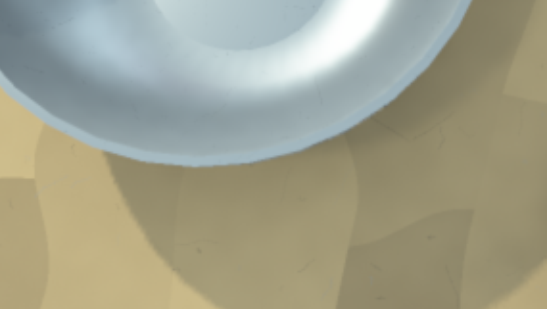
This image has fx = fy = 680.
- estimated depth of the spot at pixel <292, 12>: 26 cm
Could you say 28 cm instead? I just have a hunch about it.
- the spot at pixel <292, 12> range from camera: 26 cm
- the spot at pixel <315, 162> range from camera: 25 cm
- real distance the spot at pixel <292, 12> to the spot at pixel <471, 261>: 11 cm
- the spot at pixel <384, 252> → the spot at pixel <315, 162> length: 4 cm
